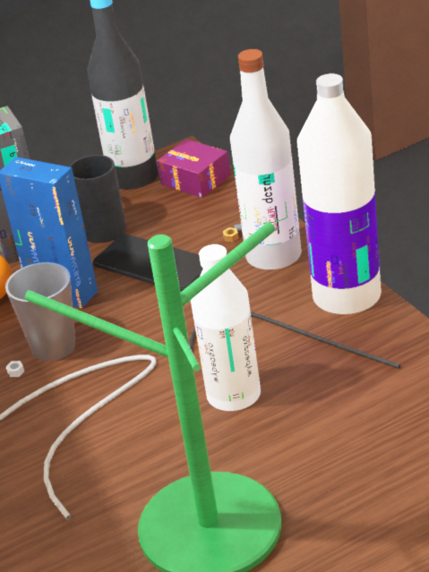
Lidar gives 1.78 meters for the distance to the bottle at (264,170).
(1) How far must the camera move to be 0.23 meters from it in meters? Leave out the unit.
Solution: 1.55
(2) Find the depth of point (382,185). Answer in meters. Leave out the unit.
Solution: 3.59
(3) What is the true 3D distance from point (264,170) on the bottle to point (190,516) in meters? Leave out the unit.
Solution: 0.49
